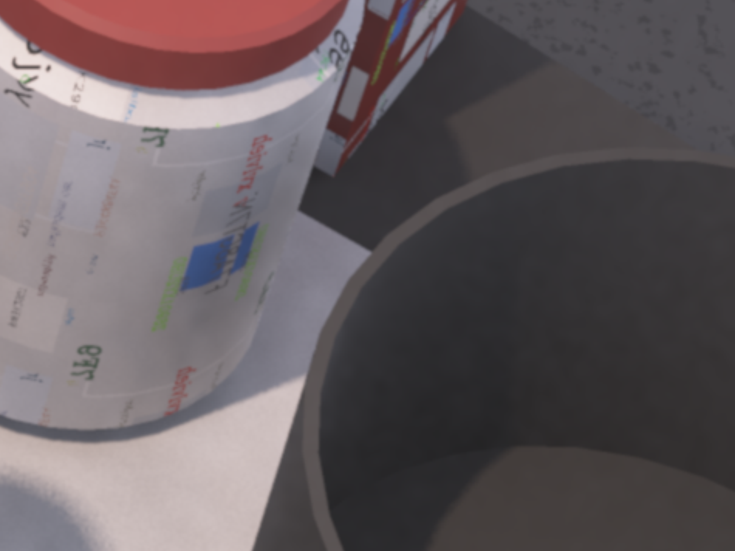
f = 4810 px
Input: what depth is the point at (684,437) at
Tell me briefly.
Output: The camera is 1020 millimeters from the point at (684,437).
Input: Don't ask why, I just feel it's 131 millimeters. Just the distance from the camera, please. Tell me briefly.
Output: Its depth is about 1020 millimeters.
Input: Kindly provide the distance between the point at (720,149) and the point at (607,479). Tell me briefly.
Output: About 1079 millimeters apart.
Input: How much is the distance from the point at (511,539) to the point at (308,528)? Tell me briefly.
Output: Roughly 129 millimeters in a straight line.
